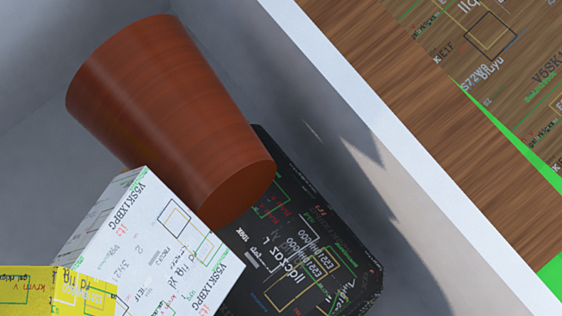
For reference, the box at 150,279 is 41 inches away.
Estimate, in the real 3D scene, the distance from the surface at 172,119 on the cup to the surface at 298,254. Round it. Taking depth into account, the surface at 172,119 on the cup and the surface at 298,254 are 5 inches apart.
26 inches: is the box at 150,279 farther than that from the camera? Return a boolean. True
